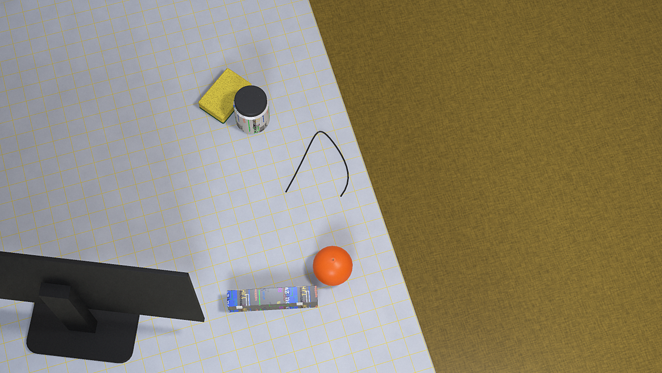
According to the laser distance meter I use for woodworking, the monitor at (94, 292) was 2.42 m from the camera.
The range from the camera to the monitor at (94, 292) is 2.42 m.
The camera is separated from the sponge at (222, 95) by 2.89 m.
